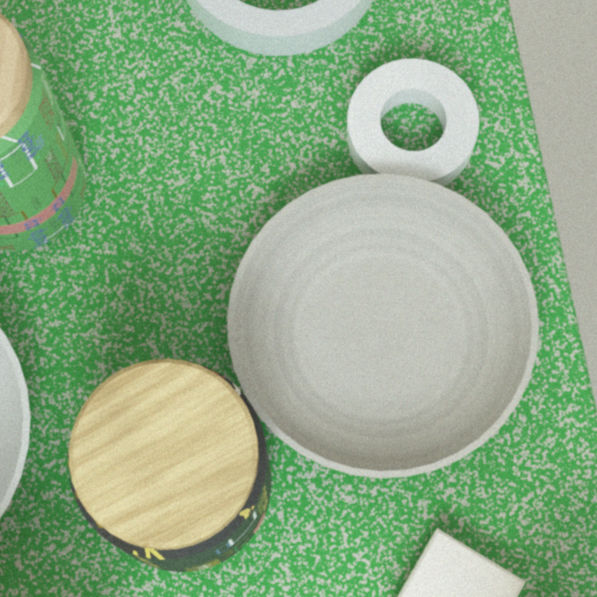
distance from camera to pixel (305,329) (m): 0.71
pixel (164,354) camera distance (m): 0.71
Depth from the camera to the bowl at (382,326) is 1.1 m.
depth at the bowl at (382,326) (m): 1.1
